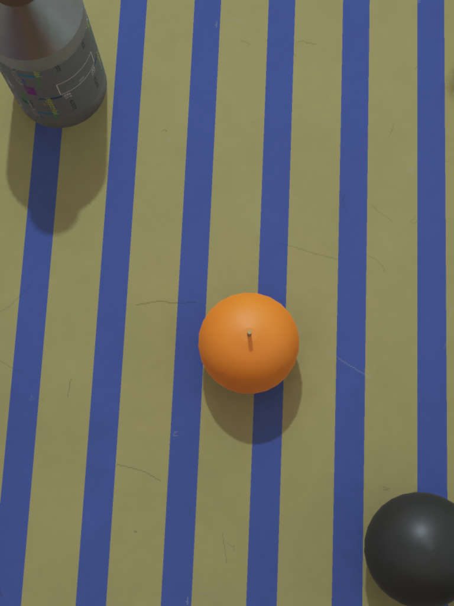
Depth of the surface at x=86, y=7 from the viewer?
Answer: 63 cm
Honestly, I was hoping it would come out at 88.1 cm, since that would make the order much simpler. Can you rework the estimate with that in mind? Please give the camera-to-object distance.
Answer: 63 cm
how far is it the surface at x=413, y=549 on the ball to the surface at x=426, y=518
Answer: 1.9 cm
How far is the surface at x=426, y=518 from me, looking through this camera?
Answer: 49.8 cm
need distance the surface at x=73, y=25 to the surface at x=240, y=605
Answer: 35.5 cm
